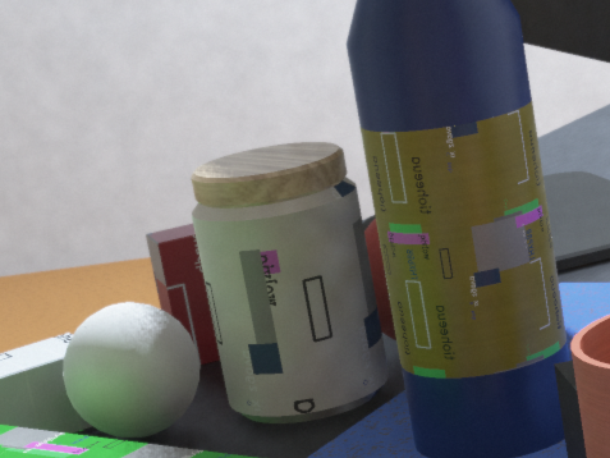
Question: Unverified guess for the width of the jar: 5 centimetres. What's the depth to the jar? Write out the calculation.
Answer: Real size ≈ 7.9 cm
Opposite edges: (208, 297), (370, 269)
Size in the image = √((370 − 208)² + (297 − 269)²) = 164 px
Focal length ≈ 1900 px
Depth = focal length × real size ÷ size in the image = 1900 × 7.9 ÷ 164 = 91.5 cm
